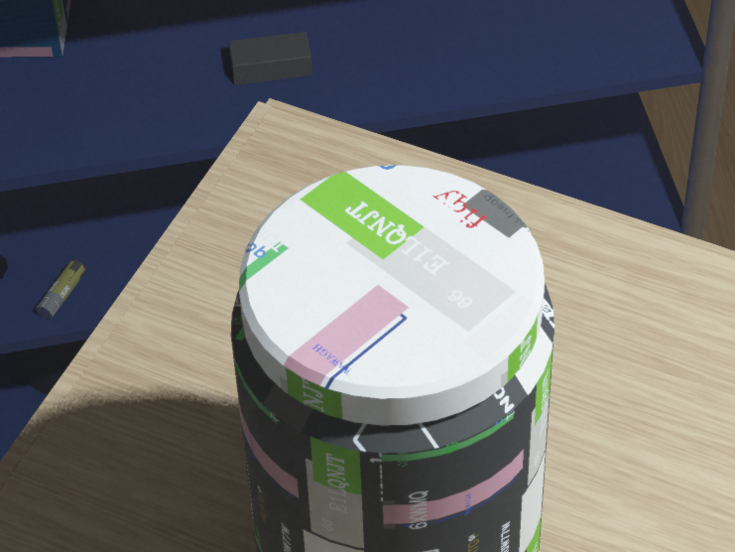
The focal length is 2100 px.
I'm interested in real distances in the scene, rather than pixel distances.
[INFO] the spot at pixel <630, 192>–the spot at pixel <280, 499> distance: 1128 mm
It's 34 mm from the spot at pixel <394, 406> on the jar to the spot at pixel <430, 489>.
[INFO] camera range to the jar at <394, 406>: 517 mm
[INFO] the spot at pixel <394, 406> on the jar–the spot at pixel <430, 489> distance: 34 mm
